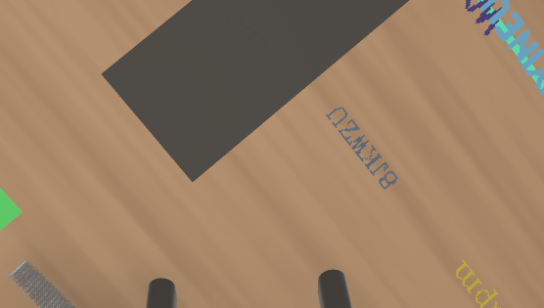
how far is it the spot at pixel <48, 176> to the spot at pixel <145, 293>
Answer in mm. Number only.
35

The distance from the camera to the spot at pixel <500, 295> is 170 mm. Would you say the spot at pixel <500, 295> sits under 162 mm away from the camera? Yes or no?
no

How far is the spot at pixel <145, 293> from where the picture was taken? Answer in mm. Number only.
150

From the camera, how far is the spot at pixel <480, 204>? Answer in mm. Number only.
168

